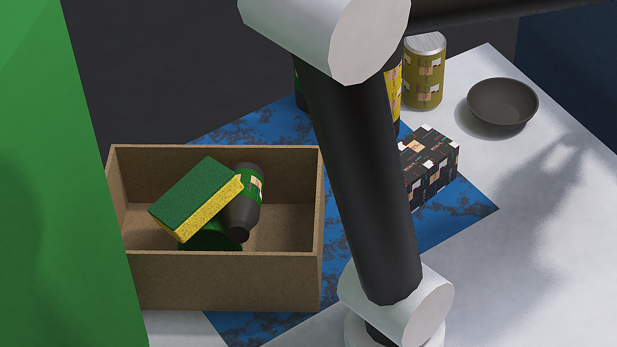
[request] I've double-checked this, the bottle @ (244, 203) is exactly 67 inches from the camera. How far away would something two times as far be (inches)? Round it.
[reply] 134 inches
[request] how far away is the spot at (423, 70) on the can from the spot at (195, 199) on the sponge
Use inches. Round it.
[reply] roughly 22 inches
